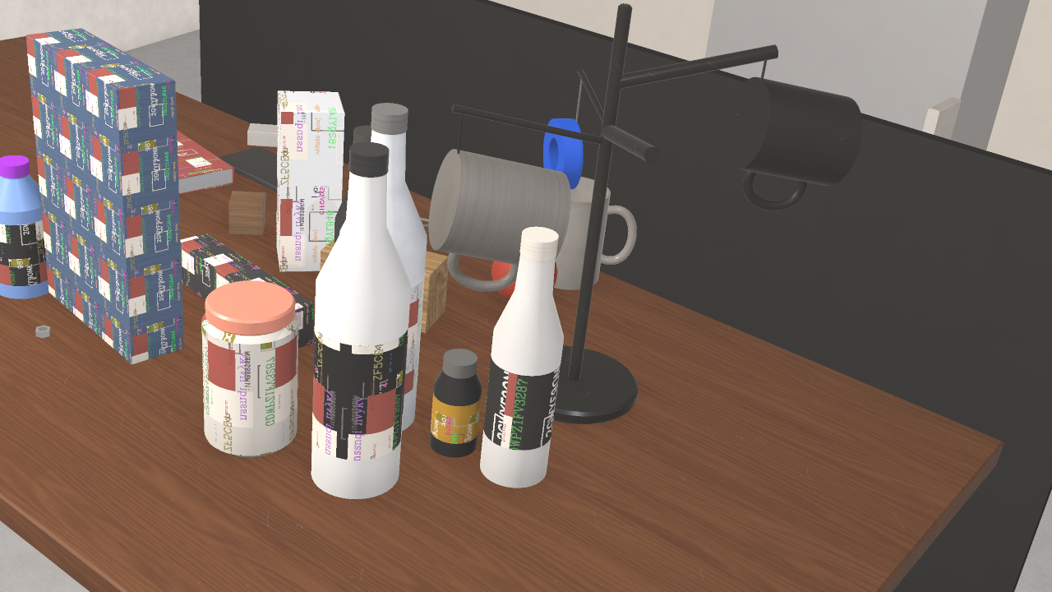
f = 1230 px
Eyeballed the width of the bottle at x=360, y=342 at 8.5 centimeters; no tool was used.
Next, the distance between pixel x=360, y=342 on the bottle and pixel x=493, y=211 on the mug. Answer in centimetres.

17.8 centimeters or so.

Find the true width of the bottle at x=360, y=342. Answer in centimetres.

7.3 centimeters

